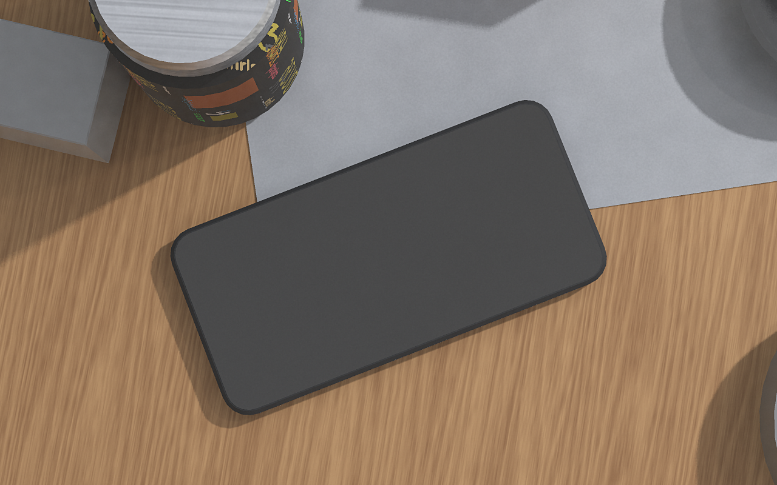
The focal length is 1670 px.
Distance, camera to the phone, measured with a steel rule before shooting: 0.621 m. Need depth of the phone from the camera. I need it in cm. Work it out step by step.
Depth: about 62.1 cm (given)
There's nothing to calculate: the depth is 62.1 cm.
